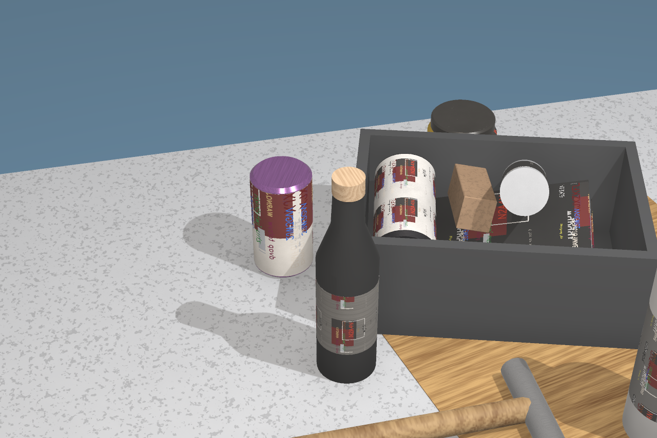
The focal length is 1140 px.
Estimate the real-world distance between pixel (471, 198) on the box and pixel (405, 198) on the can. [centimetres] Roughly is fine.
7

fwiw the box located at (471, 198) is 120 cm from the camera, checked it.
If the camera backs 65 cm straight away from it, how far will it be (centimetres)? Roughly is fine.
185

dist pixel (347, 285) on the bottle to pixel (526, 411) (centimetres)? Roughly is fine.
21

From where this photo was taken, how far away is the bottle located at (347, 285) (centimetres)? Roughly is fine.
109

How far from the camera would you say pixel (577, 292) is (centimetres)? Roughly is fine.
117

